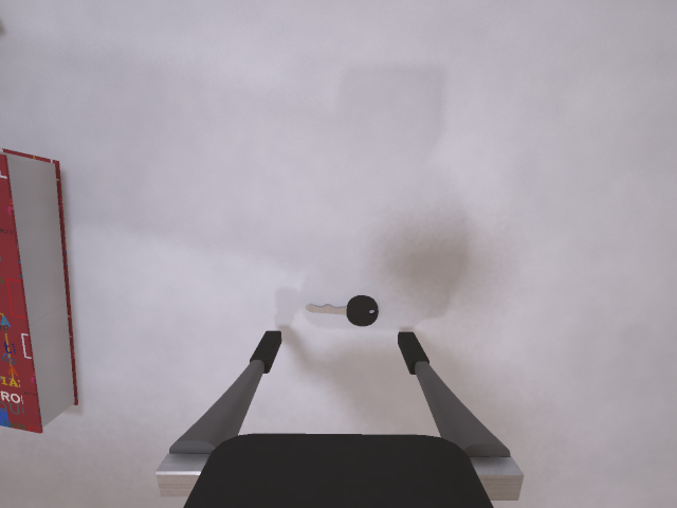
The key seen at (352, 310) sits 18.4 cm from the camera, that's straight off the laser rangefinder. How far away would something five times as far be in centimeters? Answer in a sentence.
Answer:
That comes to 92 cm.
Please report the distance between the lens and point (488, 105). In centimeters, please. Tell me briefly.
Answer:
15 cm.
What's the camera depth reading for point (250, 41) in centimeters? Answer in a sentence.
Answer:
The depth is 14.5 cm.
